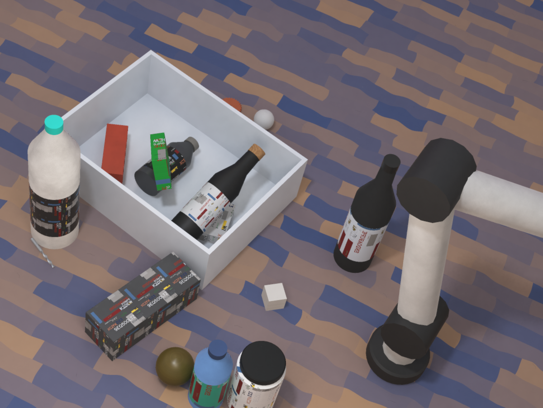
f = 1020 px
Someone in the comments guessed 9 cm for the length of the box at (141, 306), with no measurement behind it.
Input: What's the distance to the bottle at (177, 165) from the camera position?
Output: 199 cm
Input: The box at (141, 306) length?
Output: 21 cm
